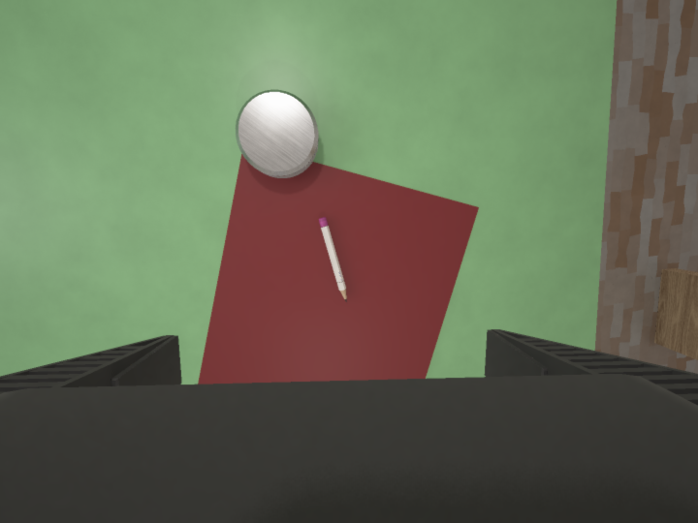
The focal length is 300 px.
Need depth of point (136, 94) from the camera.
About 32 cm.
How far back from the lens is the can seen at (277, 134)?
31 cm or so.
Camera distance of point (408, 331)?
Estimated at 40 cm.
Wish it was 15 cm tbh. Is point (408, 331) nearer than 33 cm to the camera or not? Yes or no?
no
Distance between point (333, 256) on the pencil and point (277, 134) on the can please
About 15 cm.
